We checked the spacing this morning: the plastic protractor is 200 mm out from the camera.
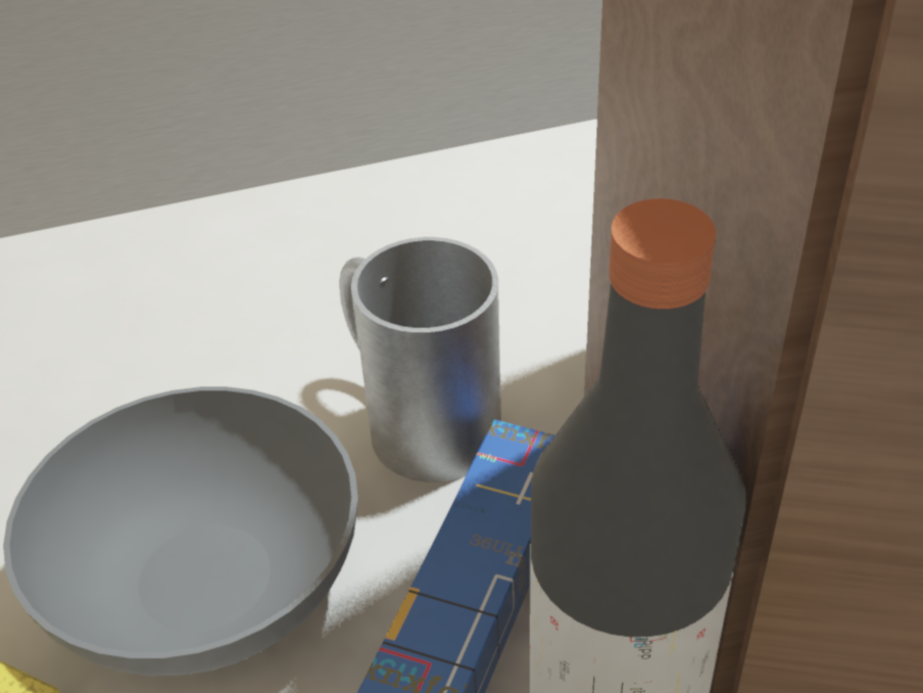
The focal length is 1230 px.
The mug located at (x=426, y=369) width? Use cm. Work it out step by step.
Distance ≈ 64.2 cm
Edge pixels: (361, 361), (500, 358)
Apparent size = √((500 − 361)² + (361 − 358)²) = 139 px
Real size = distance × apparent size / focal length = 64.2 × 139 / 1230 = 7.3 cm
